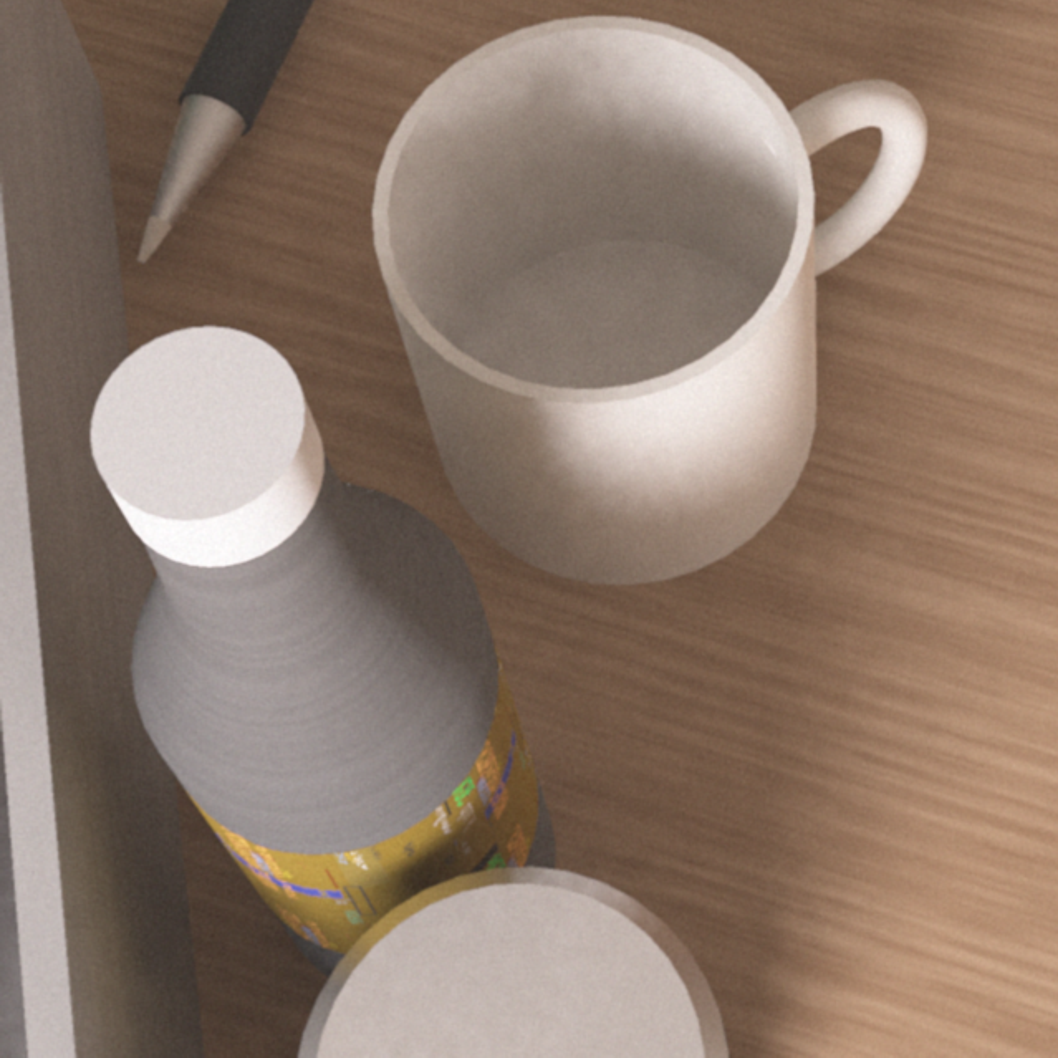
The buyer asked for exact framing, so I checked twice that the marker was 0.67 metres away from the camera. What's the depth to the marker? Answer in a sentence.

The camera is 0.67 metres from the marker.

